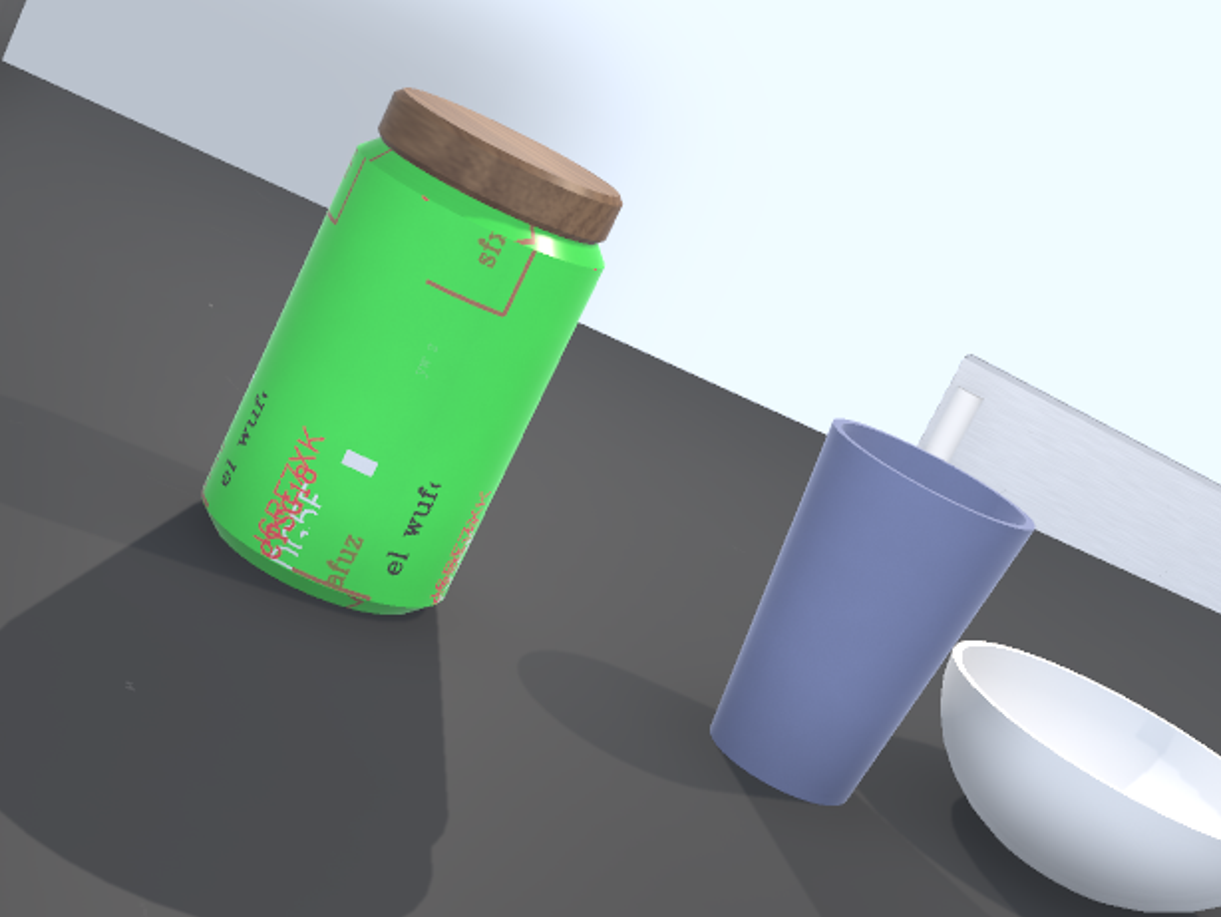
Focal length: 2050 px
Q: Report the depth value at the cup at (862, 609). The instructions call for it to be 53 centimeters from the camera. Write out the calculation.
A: Real size ~ 11.7 cm
Edge pixels: (776, 788), (941, 459)
Apparent size = sqrt((941 - 776)**2 + (788 - 459)**2) = 368 px
Depth = focal length * real size / apparent size = 2050 * 11.7 / 368 = 65.2 cm
